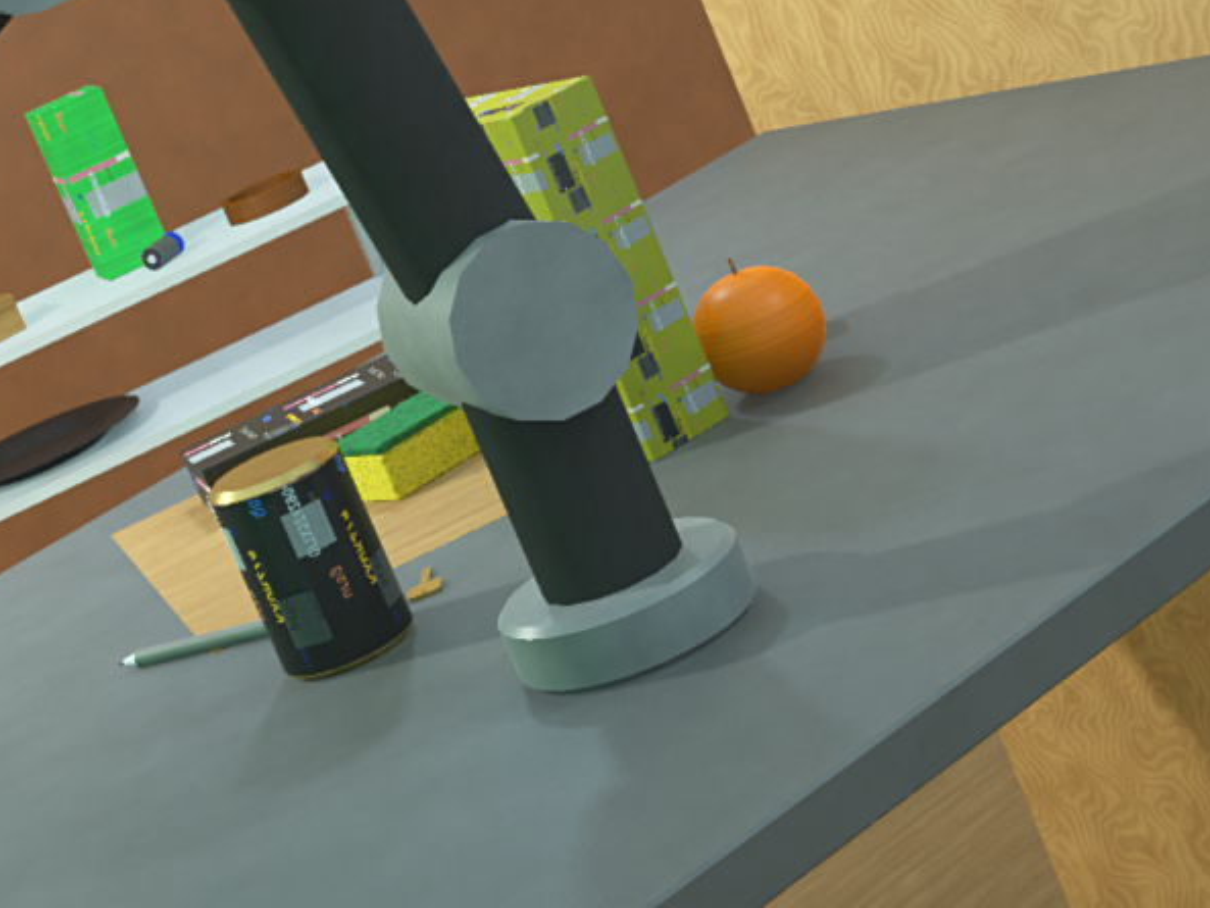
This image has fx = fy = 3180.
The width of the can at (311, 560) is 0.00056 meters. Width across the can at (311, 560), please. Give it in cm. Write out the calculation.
0.00056 meters can't be right, so I'll go by the picture.
Distance ≈ 165.1 cm
Edges: (247, 588), (376, 531)
Span in the image = √((376 - 247)² + (588 - 531)²) = 141 px
Real span = distance × span in the image / focal length = 165.1 × 141 / 3180 = 7.3 cm
